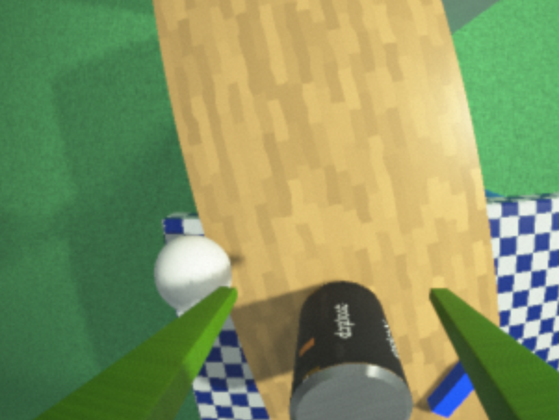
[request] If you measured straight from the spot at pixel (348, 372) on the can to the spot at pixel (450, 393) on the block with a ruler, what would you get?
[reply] 173 mm
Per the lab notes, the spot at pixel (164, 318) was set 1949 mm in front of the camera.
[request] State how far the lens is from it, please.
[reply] 1949 mm
